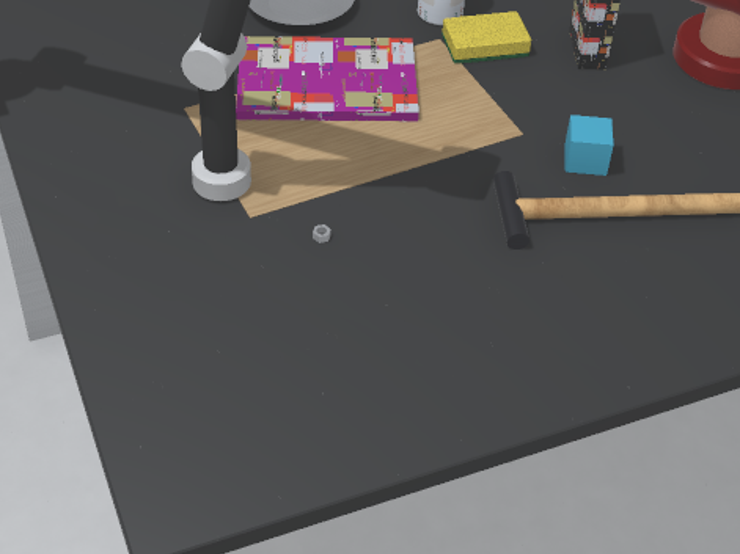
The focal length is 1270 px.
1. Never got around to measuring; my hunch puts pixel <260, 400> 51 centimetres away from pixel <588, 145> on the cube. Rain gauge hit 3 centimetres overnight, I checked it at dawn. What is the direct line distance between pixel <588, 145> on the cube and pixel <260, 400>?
54 centimetres.
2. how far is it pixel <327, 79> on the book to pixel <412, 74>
11 centimetres.
